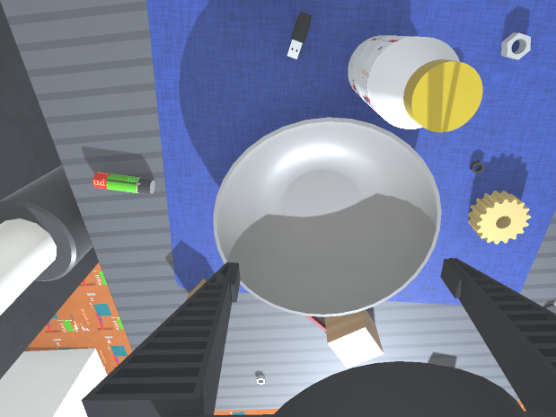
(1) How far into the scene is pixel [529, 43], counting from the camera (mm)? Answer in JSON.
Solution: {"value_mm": 259}
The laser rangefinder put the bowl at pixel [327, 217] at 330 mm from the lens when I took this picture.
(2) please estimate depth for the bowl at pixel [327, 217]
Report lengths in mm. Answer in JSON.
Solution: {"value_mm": 330}
